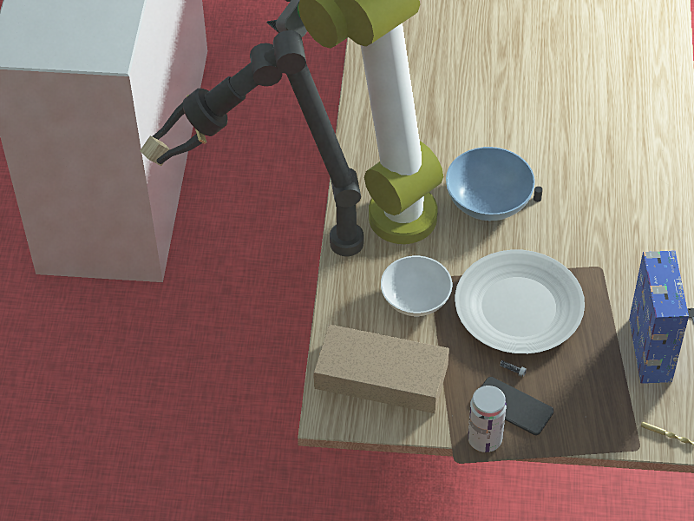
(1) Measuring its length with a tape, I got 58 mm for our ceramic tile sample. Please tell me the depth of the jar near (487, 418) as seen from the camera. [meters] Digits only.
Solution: 3.01
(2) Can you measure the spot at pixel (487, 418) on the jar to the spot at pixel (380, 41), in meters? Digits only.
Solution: 0.71
